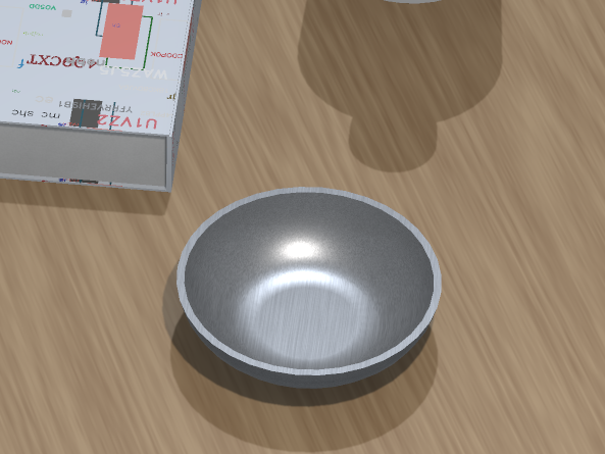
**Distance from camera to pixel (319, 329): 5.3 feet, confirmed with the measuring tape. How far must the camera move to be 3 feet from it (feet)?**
2.3 feet

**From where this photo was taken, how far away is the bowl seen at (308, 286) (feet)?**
5.3 feet

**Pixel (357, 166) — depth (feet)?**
5.5 feet

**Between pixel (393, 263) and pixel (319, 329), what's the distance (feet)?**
0.1 feet

